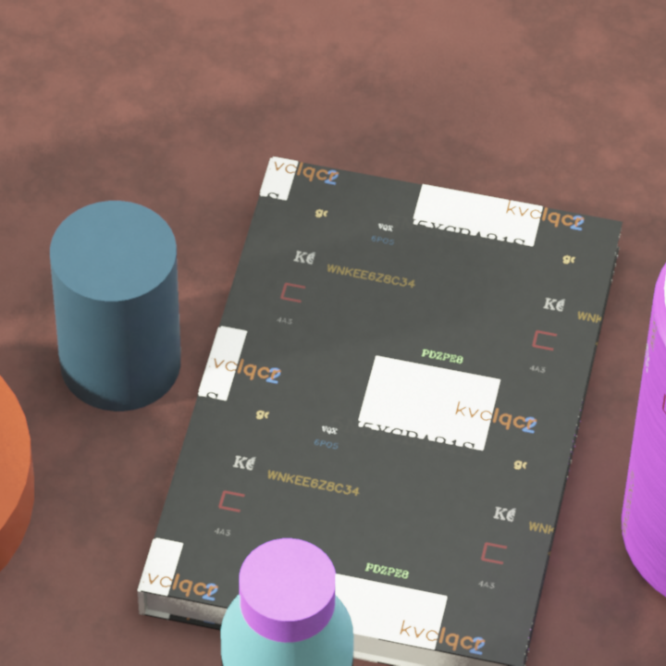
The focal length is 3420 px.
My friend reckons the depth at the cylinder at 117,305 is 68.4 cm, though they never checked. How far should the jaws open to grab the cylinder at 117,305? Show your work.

Distance from the camera ~ 119.2 cm
Opposite edges: (55, 309), (178, 303)
Apparent size = sqrt((178 - 55)**2 + (309 - 303)**2) = 123 px
Real size = distance from the camera * apparent size / focal length = 119.2 * 123 / 3420 = 4.3 cm
